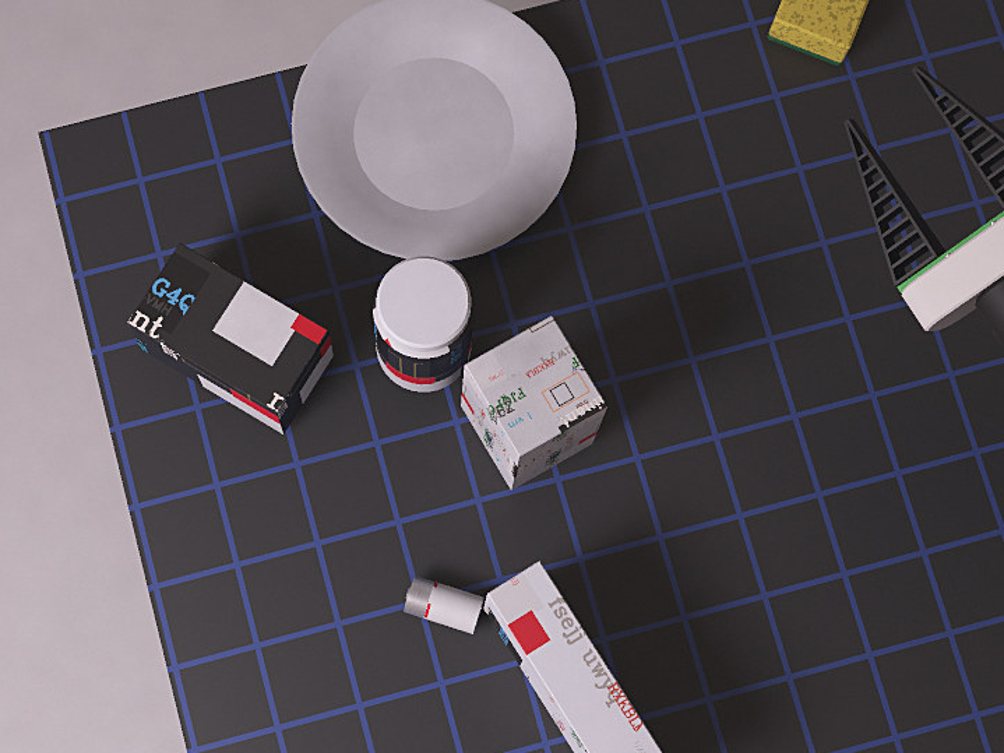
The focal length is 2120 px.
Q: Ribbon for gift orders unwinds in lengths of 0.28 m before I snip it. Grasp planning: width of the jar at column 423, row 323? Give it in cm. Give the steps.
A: Depth ≈ 137.1 cm
Opposite edges: (374, 324), (472, 324)
Span in pixels = 472 − 374 = 98 px
Physical span = depth × span in pixels / focal length = 137.1 × 98 / 2120 = 6.3 cm
